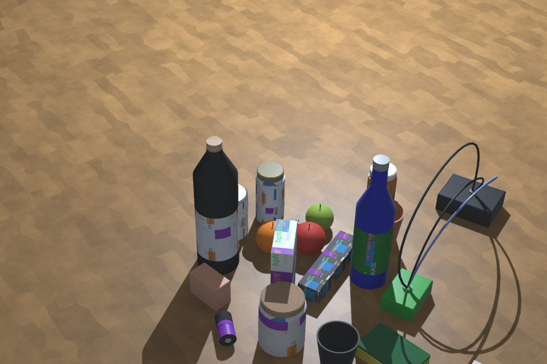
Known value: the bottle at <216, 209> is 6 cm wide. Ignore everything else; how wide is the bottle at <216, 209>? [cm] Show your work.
True size ≈ 6.0 cm (as stated)
No estimate is needed, so the answer is 6.0 cm.
